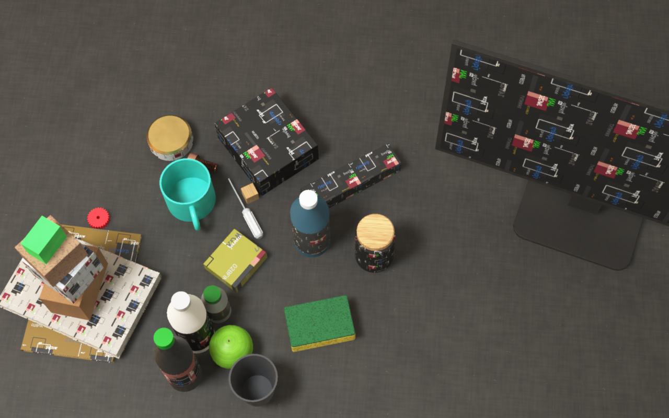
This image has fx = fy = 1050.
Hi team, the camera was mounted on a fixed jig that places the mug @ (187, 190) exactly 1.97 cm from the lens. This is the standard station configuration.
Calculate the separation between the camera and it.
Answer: About 1.97 metres, going by the photo. Is 1.97 cm a typo?
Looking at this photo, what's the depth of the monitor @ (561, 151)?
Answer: 1.75 metres
